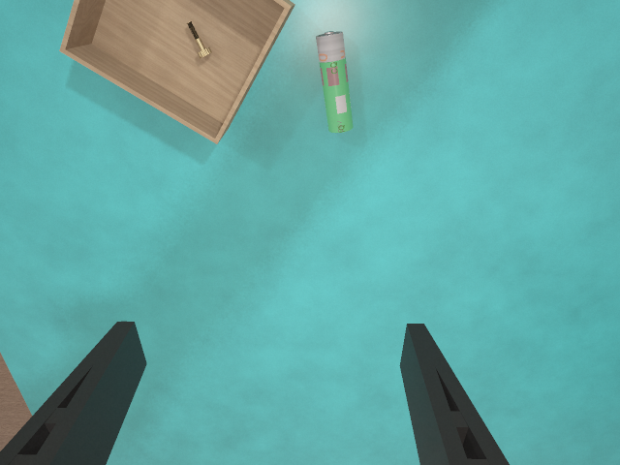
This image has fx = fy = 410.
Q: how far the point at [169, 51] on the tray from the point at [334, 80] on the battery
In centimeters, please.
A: 11.9
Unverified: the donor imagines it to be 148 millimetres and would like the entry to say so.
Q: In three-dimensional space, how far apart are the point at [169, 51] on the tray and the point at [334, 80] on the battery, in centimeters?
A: 11.9
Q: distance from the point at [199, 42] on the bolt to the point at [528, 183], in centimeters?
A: 27.3
